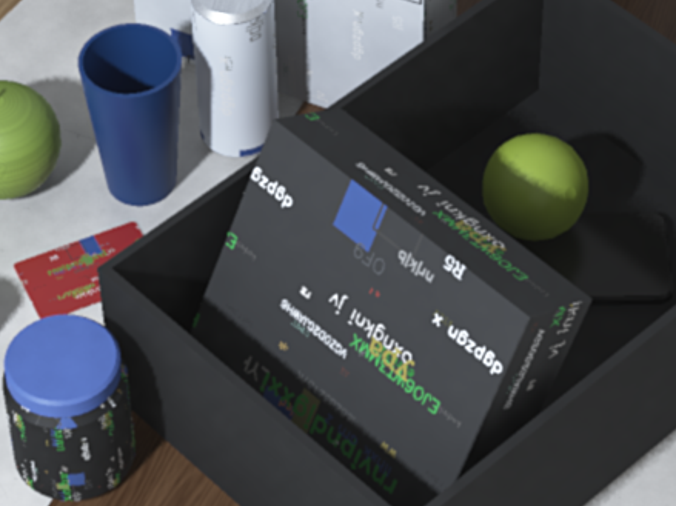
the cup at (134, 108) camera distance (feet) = 5.7
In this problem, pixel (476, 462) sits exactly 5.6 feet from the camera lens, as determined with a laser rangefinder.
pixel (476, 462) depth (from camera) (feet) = 5.6
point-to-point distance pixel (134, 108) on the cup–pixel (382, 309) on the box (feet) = 0.9
